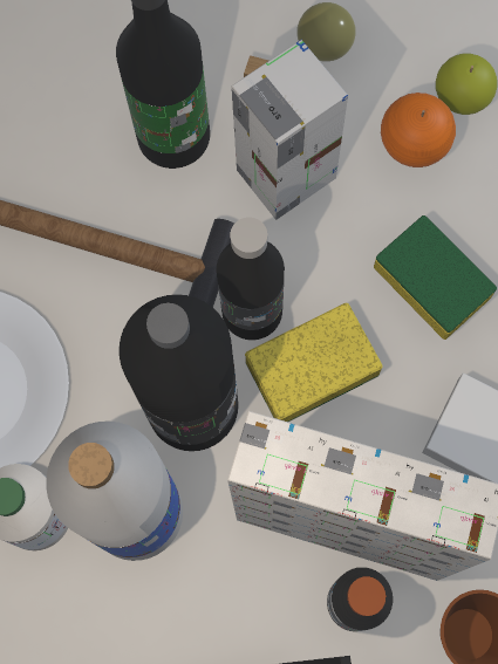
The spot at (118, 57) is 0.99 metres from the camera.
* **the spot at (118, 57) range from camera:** 0.99 metres.
